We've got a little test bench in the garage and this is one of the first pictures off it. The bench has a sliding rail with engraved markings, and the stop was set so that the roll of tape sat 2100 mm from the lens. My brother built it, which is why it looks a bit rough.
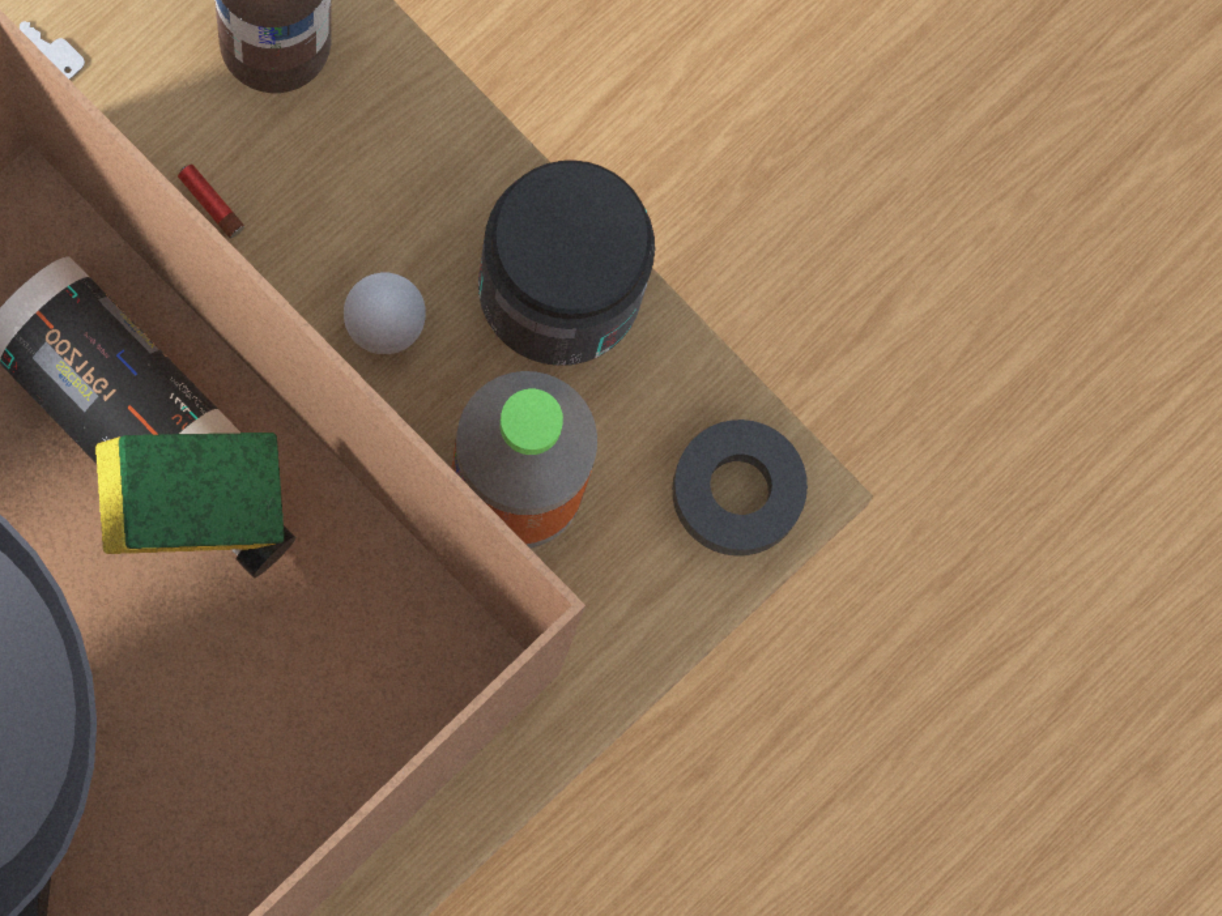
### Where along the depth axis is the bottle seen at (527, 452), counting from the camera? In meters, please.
1.96 m.

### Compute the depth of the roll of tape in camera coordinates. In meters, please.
2.1 m.

